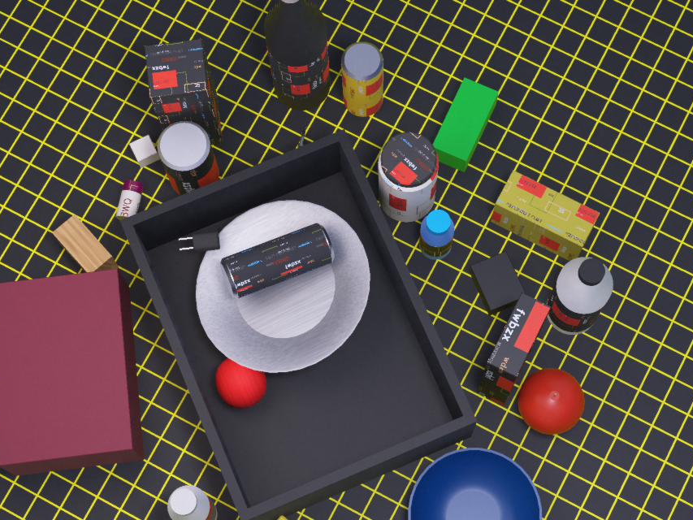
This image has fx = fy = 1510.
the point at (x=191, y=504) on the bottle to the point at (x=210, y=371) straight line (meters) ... 0.23
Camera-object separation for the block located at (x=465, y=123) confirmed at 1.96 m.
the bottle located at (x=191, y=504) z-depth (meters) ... 1.74
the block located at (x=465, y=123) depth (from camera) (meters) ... 1.96
